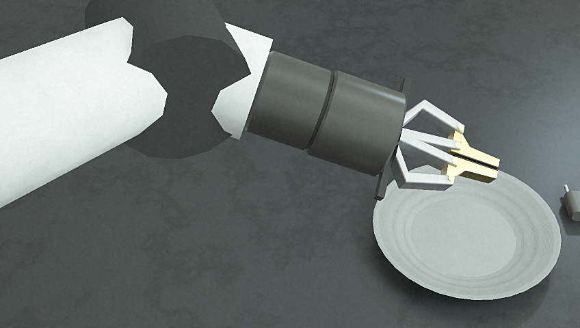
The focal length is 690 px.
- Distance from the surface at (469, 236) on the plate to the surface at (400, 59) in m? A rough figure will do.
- 0.37 meters
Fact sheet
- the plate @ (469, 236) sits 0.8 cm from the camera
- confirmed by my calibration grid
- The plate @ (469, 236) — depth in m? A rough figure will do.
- Roughly 0.8 meters. The 0.8 cm figure must have the wrong number or unit.
